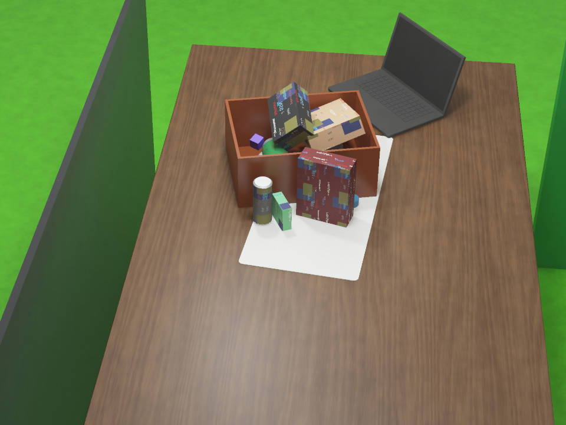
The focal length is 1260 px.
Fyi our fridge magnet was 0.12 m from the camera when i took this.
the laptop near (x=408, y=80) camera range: 4.04 m.
